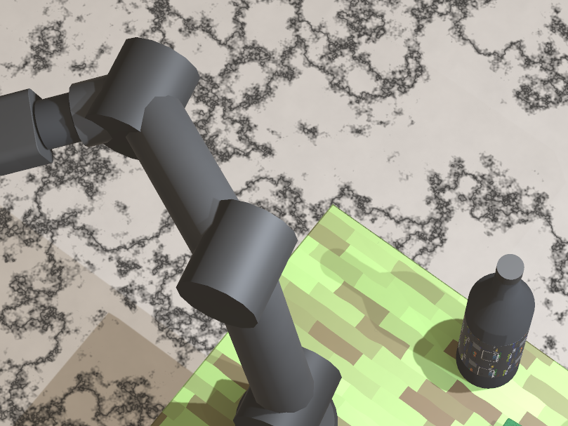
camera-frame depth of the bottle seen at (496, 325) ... 3.07 meters
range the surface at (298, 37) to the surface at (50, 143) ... 1.57 meters
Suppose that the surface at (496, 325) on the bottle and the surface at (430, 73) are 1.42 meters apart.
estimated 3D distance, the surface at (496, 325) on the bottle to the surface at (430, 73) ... 1.42 meters
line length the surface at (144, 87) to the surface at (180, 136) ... 0.07 meters
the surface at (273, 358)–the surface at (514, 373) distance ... 0.42 meters
